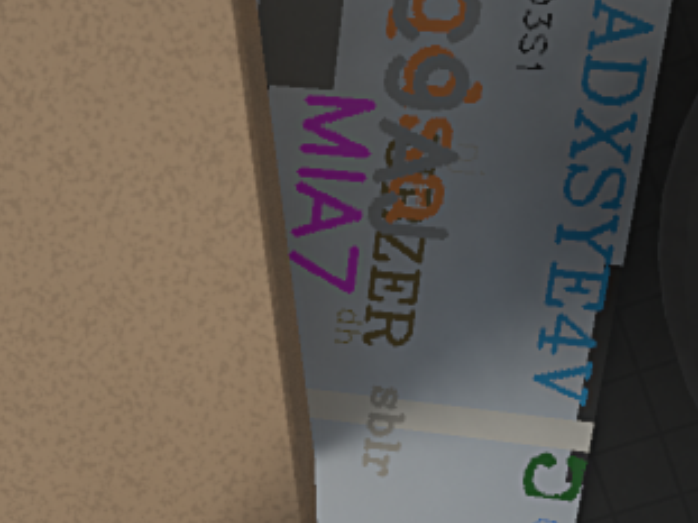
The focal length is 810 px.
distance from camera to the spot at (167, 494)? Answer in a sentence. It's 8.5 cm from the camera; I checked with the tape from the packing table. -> Seen from the camera, the spot at (167, 494) lies at a depth of 8.5 cm.
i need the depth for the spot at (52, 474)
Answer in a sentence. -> The range from the camera to the spot at (52, 474) is 8.4 cm.
